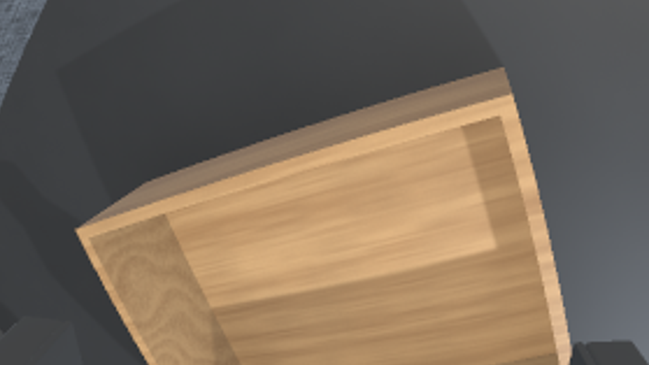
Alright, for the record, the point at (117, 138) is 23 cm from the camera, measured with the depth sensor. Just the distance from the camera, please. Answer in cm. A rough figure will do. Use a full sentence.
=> The scene depth at the point at (117, 138) is 23 cm.
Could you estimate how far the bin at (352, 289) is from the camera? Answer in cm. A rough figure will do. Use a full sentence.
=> The distance between the lens and the bin at (352, 289) is 22 cm.
